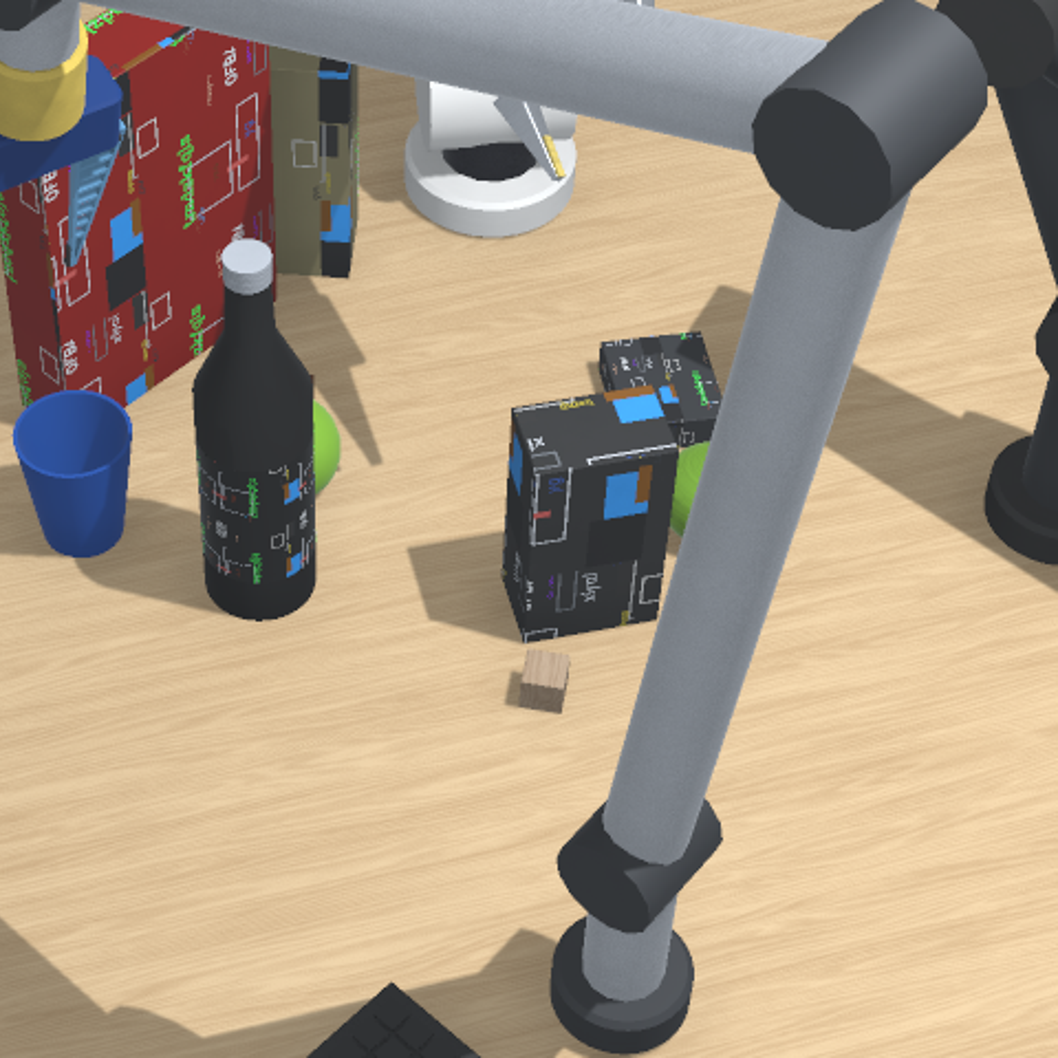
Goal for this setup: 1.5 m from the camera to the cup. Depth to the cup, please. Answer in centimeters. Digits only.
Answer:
187
